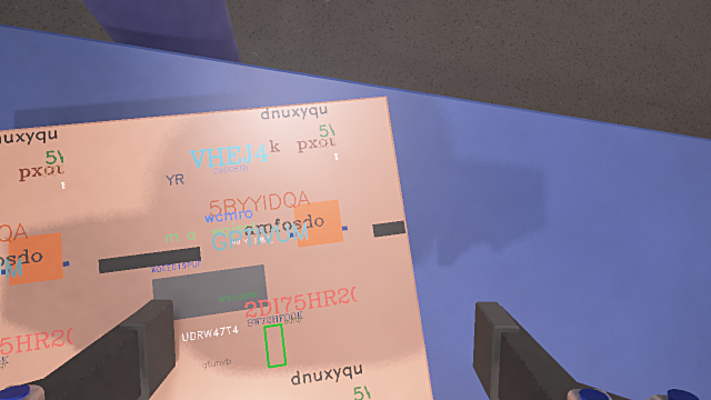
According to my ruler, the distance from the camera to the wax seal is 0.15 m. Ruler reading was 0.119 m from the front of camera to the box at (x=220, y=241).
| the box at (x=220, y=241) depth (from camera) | 0.119 m |
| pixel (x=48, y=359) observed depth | 0.11 m |
